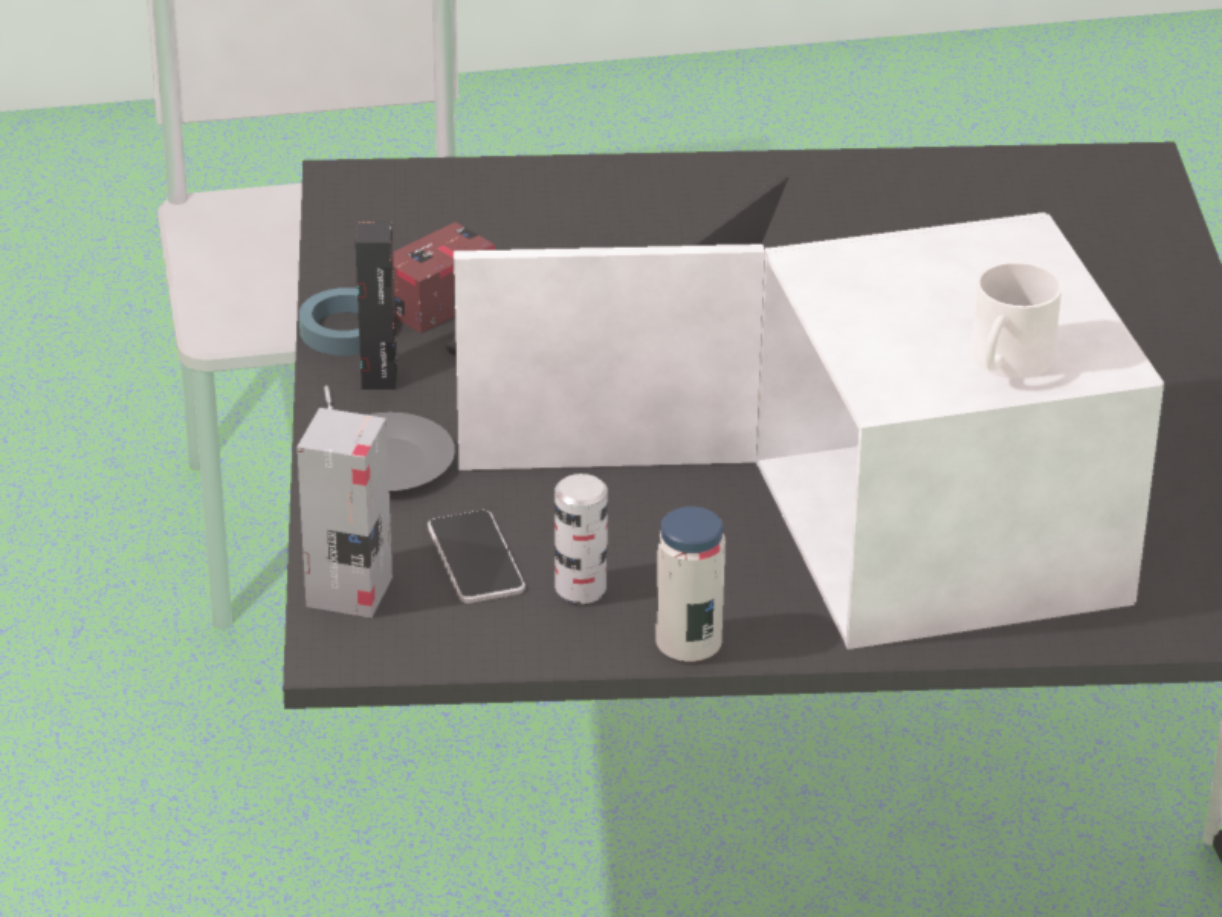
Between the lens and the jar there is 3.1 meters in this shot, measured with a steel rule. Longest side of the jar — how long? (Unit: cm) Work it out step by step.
Depth = 310.0 cm (as stated)
Edges: (687, 661), (693, 508)
Size in the image = √((693 − 687)² + (661 − 508)²) = 153 px
Focal length ≈ 3330 px
True size = depth × size in the image ÷ focal length = 310.0 × 153 ÷ 3330 = 14.2 cm
